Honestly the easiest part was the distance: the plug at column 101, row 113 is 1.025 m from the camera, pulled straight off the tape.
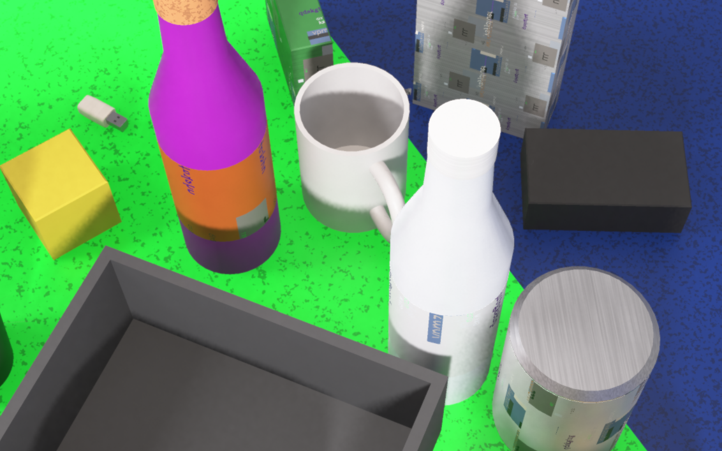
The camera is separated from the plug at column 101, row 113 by 1.025 m.
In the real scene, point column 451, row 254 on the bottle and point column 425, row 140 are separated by 0.315 m, point to point.
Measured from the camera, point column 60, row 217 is 0.93 m away.
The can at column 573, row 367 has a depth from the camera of 0.759 m.
